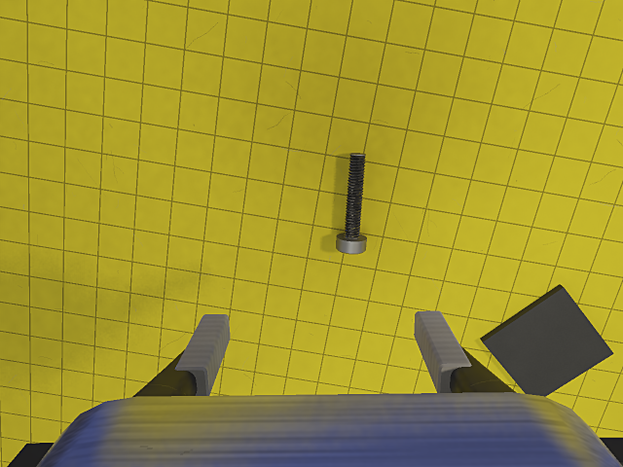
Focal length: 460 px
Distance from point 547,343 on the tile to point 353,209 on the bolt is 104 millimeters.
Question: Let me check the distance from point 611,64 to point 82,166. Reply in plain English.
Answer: 205 millimeters

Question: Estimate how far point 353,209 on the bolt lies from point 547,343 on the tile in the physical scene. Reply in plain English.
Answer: Based on your figure, 104 millimeters.

